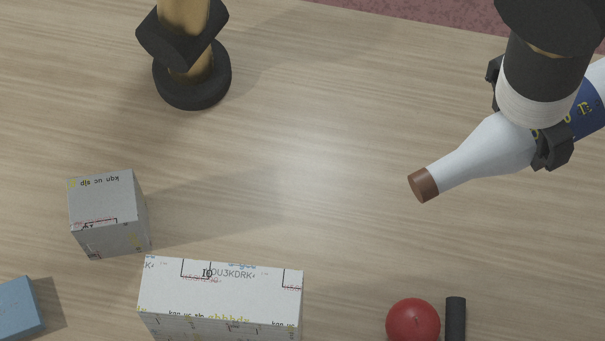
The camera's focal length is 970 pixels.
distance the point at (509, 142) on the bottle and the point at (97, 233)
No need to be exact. roughly 51 cm
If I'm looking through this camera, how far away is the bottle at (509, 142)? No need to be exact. It's about 90 cm away.
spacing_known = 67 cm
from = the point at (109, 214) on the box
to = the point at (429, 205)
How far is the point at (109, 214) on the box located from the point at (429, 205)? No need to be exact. It comes to 67 cm.
